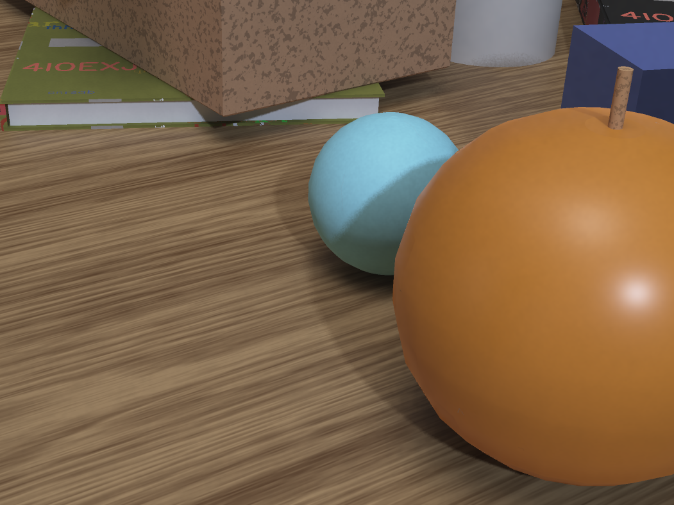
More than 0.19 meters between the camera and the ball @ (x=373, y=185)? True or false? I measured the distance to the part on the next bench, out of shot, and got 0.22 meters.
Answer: True.
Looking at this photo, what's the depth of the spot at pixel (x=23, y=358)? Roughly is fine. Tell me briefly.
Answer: It's about 0.22 meters away.
